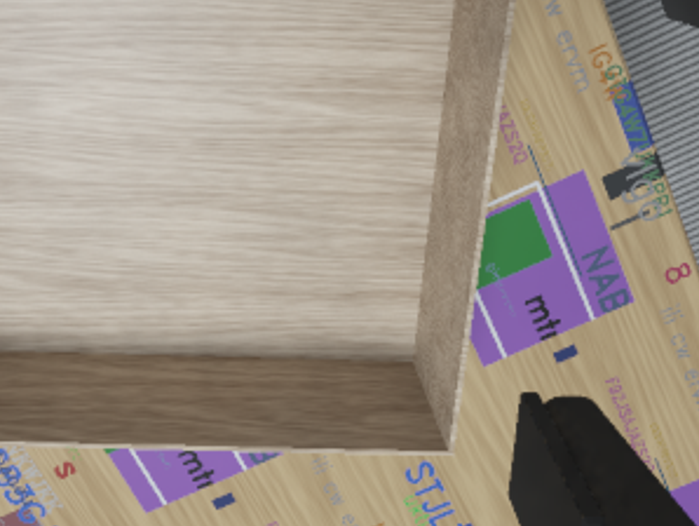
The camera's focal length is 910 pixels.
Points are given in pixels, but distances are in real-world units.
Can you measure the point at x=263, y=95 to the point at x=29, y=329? 142 mm
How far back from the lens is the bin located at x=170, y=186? 361 mm
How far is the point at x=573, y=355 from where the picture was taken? 422 mm
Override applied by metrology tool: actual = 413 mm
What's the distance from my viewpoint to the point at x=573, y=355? 413 mm
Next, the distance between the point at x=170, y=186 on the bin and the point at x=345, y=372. 107 mm
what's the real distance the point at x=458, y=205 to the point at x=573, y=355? 116 mm
